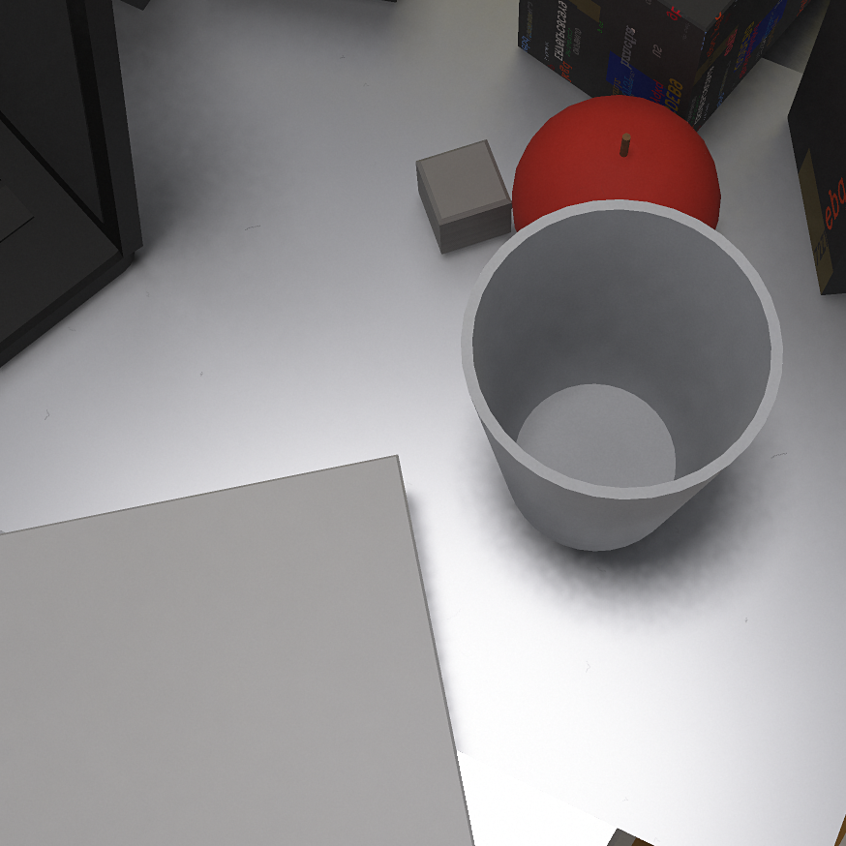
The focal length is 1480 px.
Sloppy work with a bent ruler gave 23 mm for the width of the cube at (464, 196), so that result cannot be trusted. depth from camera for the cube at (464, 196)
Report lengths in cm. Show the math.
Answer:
Physical size ≈ 2.8 cm
Edge pixels: (424, 208), (503, 184)
Apparent size = √((503 - 424)² + (208 - 184)²) = 83 px
Distance = focal length · physical size / apparent size = 1480 · 2.8 / 83 = 49.9 cm
